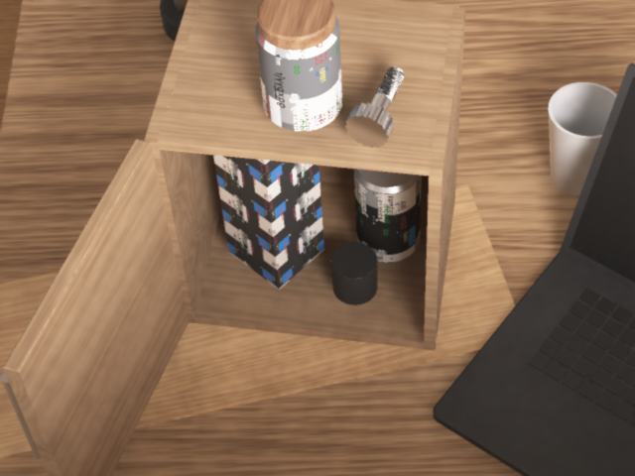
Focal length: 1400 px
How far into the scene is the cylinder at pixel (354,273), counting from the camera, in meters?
1.389 meters
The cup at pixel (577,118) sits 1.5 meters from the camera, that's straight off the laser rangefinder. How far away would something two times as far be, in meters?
3 meters
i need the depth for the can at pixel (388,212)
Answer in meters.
1.379 meters
